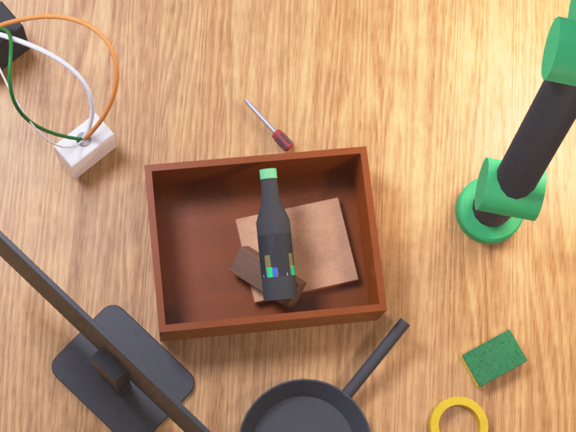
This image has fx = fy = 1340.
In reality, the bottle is 6 cm wide.
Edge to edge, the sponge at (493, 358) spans 7 cm.
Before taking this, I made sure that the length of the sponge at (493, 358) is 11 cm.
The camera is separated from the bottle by 240 cm.
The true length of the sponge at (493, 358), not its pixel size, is 11 cm.
